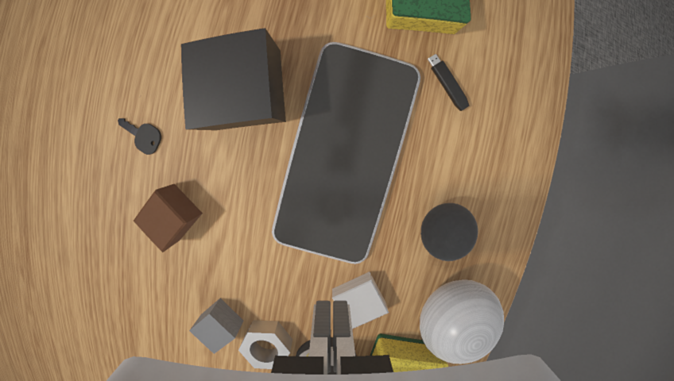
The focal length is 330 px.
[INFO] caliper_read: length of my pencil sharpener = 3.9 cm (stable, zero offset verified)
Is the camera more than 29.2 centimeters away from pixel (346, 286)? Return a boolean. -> false
